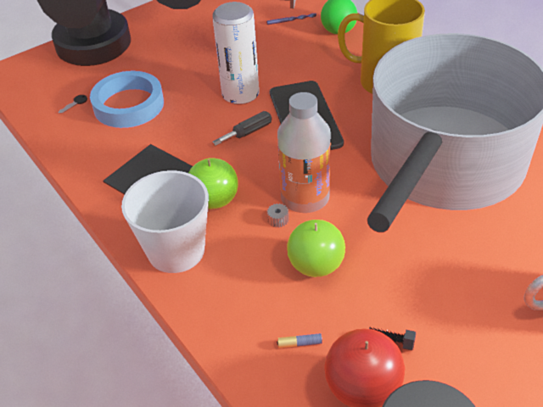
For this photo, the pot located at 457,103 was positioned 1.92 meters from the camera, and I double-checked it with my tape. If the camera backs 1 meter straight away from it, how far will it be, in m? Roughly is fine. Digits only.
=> 2.92
